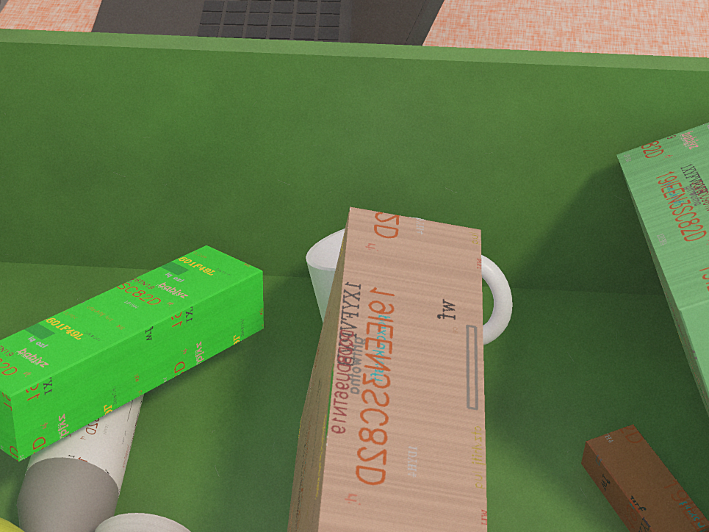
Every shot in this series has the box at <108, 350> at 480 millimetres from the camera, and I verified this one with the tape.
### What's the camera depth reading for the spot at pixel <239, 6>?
approximately 791 millimetres

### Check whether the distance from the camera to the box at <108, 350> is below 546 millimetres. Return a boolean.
true

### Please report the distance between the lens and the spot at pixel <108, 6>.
approximately 792 millimetres

